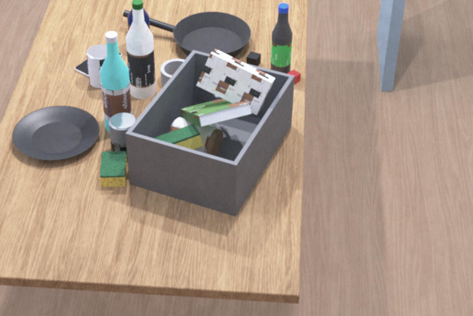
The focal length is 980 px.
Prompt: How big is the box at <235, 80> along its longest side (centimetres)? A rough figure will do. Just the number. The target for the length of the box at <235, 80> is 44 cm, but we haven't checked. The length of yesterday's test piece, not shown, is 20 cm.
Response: 18

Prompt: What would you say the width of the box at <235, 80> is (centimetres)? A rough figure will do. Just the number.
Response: 10

